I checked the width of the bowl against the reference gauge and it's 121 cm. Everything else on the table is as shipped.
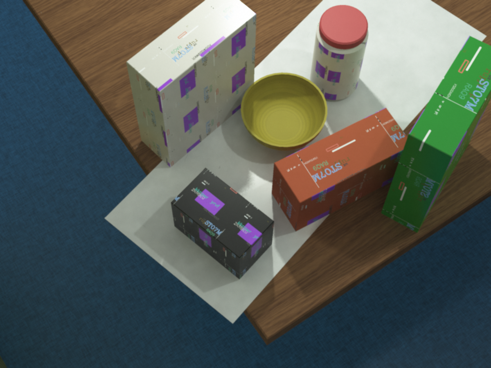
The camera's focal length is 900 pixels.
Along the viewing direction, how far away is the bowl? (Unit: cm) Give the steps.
121 cm can't be right, so I'll go by the picture.
Actual size ≈ 12.1 cm
Endpoints: (241, 111), (327, 111)
Size in pixels = 327 − 241 = 86 px
Distance = focal length × actual size ÷ size in pixels = 900 × 12.1 ÷ 86 = 126.6 cm
